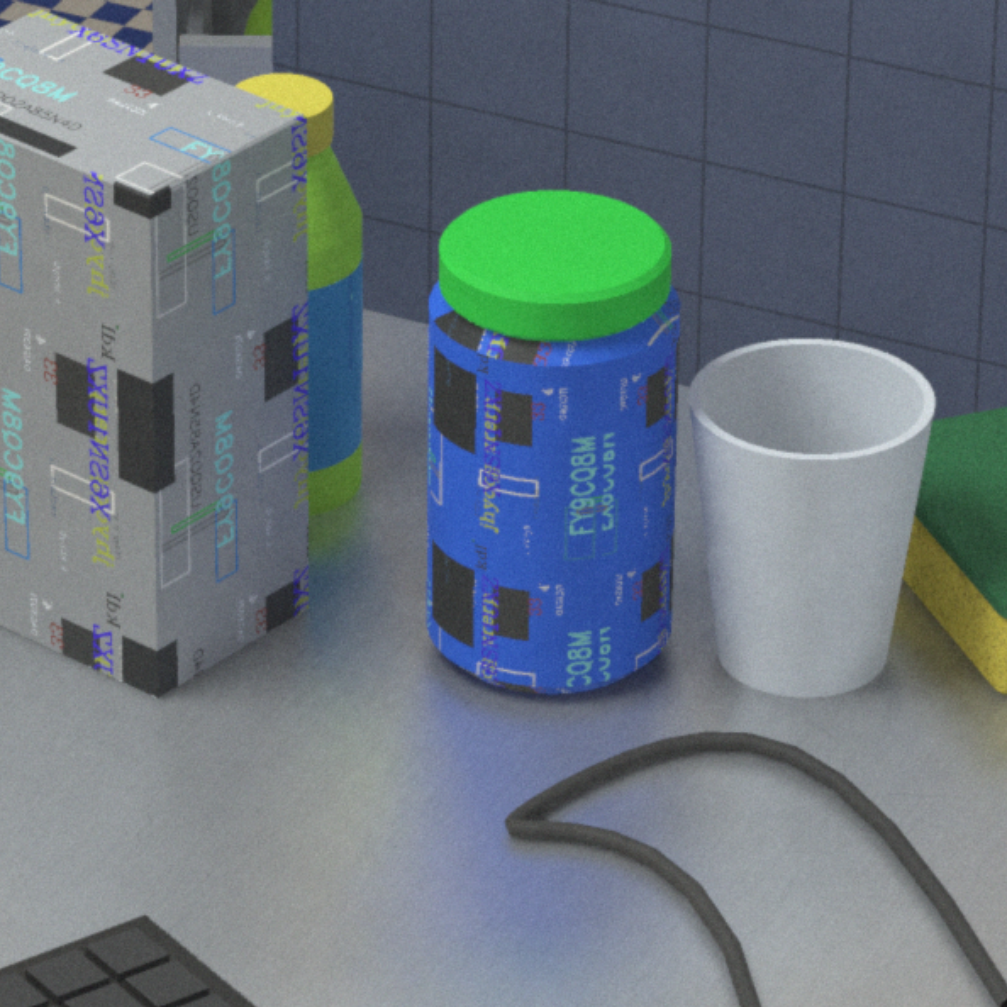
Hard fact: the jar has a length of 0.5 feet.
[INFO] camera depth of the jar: 7.2 feet
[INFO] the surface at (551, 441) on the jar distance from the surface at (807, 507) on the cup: 0.3 feet
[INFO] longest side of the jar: 0.5 feet
